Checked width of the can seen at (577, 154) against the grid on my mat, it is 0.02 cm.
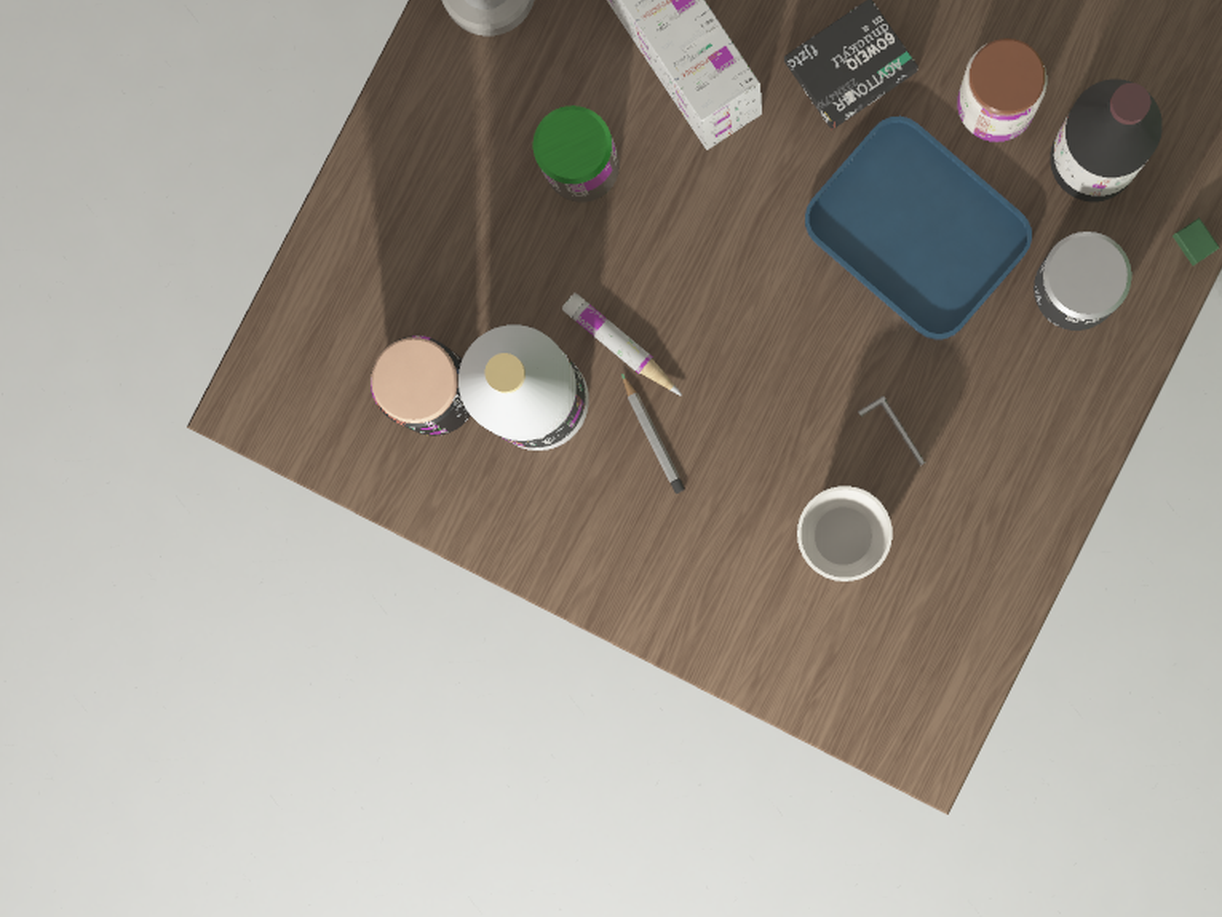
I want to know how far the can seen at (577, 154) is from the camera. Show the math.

0.02 cm can't be right, so I'll go by the picture.
Physical size: about 6.4 cm
Opposite edges: (542, 171), (610, 137)
Apparent size = sqrt((610 - 542)^2 + (171 - 137)^2) = 76 px
Focal length: about 3060 px
Distance = focal length * physical size / apparent size = 3060 * 6.4 / 76 = 257.7 cm
